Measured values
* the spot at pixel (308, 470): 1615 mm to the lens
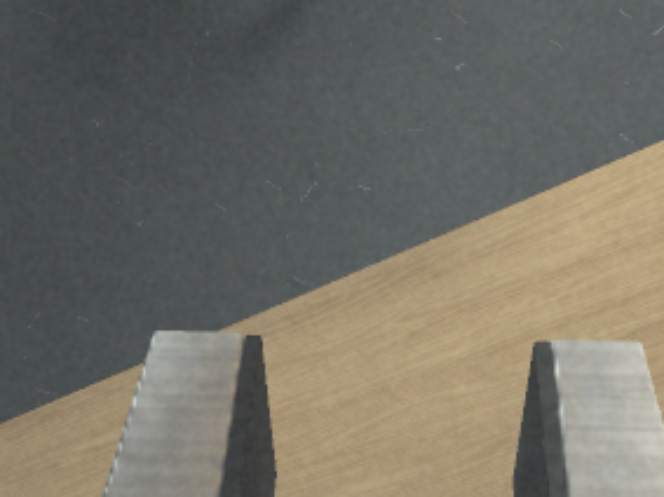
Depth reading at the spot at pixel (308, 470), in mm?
That's given as 1615 mm.

